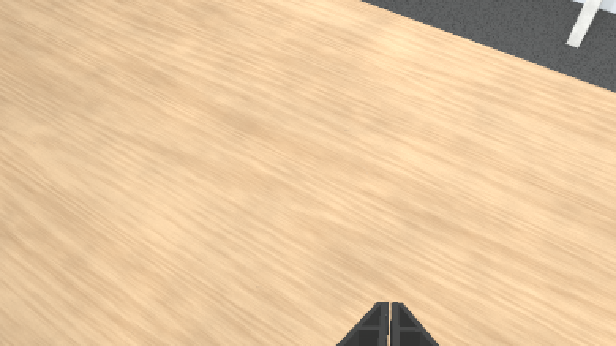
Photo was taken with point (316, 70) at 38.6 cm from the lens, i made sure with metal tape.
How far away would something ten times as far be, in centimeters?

386

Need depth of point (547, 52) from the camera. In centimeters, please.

161.7

